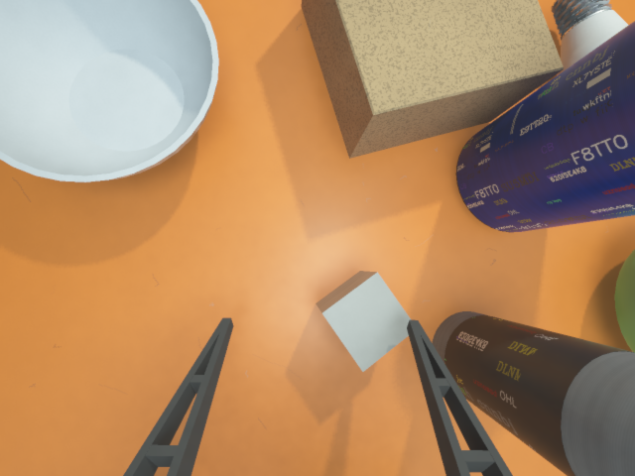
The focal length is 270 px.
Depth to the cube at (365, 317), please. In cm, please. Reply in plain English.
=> Measured from the camera, the cube at (365, 317) is 13.5 cm away.
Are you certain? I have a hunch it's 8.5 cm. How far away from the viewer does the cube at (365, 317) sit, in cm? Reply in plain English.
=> The z-distance from the camera to the cube at (365, 317) is 13.5 cm.
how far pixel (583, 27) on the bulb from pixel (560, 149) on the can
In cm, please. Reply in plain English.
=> The straight-line distance between pixel (583, 27) on the bulb and pixel (560, 149) on the can is 13.4 cm.
